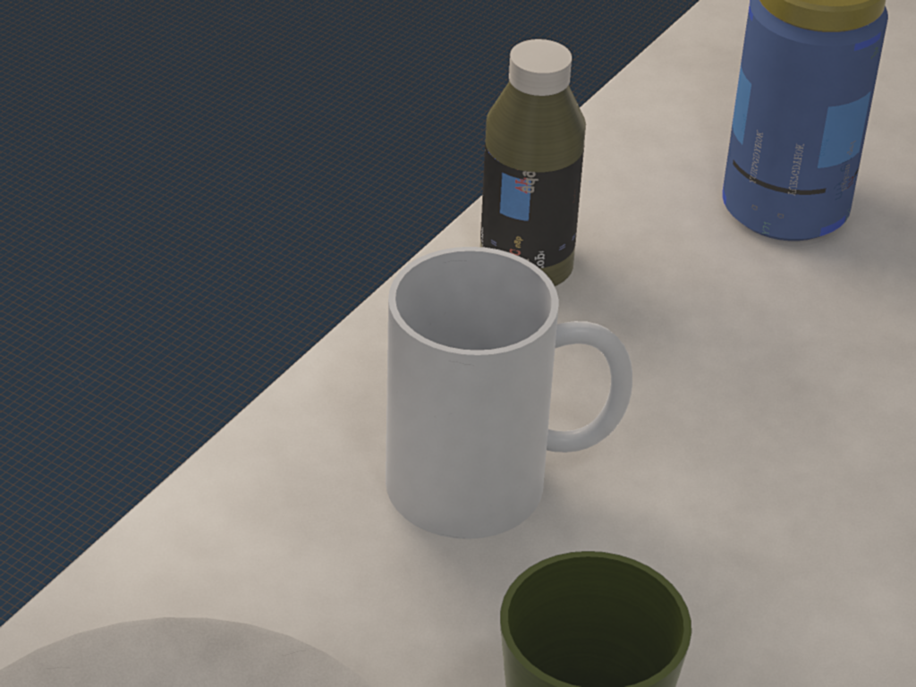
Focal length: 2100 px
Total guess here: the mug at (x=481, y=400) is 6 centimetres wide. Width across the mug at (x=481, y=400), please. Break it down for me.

Depth ≈ 93.2 cm
Edge pixels: (387, 391), (631, 395)
Span in the image = √((631 − 387)² + (395 − 391)²) = 244 px
Physical span = depth × span in the image / focal length = 93.2 × 244 / 2100 = 10.8 cm
